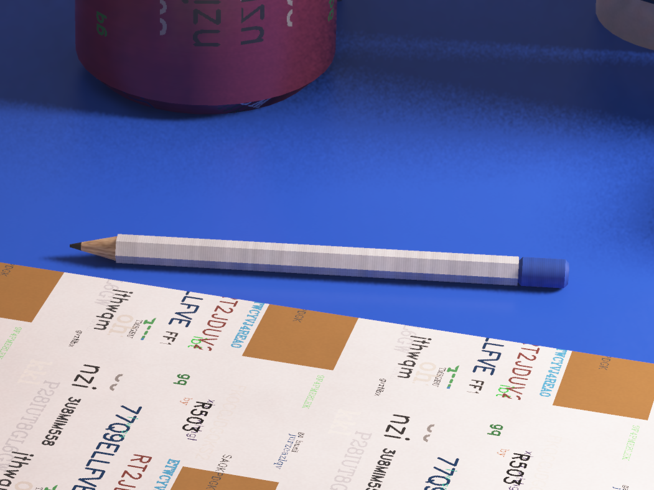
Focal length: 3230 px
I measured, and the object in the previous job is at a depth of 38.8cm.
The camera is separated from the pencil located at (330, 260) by 84.3cm.
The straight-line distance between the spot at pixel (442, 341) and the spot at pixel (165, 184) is 10.9cm.
